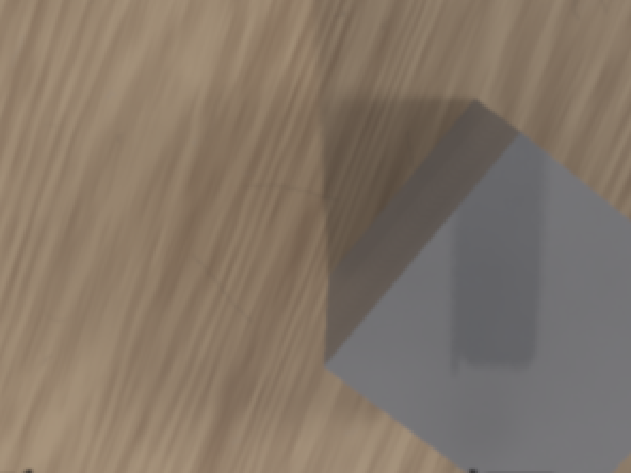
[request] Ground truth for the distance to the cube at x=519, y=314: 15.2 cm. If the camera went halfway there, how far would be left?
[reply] 7.6 cm
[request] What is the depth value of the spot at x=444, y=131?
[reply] 19.6 cm
